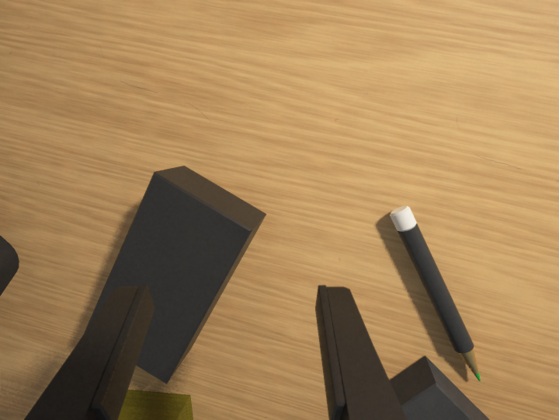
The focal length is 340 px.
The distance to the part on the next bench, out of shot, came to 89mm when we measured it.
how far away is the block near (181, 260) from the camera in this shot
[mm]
162mm

